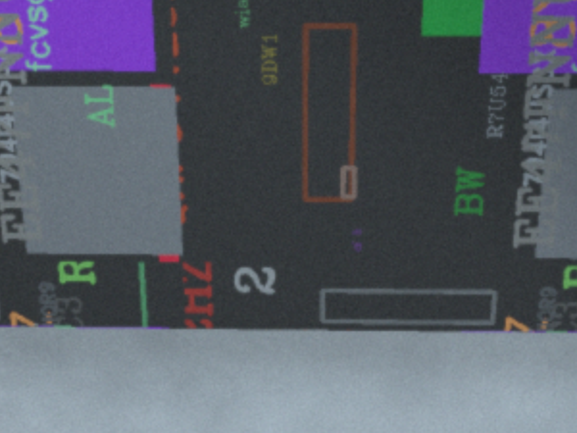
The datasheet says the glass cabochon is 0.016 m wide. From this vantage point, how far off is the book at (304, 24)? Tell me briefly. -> Depth: 0.261 m.
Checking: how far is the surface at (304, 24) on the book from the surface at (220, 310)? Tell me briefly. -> Roughly 0.088 m in a straight line.
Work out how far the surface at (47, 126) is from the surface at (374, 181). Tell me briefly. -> Estimated: 0.09 m.
